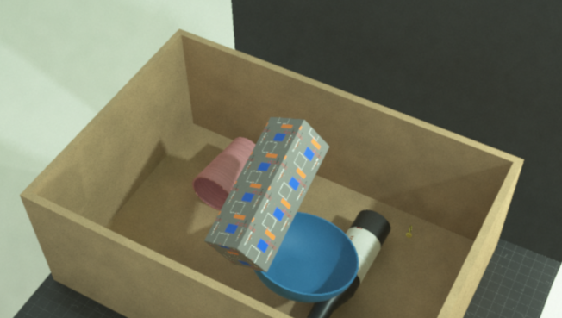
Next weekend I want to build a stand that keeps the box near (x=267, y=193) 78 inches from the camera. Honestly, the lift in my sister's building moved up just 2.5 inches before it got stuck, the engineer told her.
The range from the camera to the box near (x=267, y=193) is 45.8 inches.
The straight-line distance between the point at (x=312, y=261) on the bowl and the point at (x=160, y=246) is 10.4 inches.
